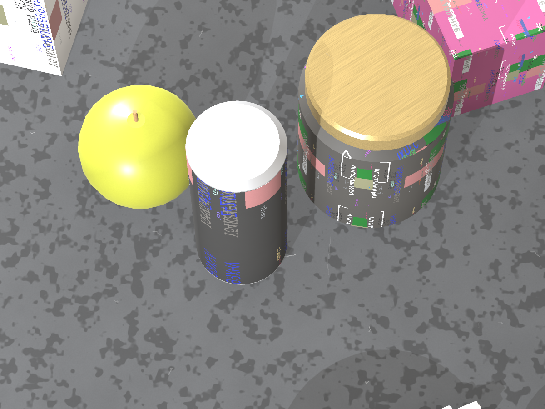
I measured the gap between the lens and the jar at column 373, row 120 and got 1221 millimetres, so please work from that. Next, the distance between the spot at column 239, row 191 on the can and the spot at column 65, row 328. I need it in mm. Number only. 223
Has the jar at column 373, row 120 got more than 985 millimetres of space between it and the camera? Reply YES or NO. YES
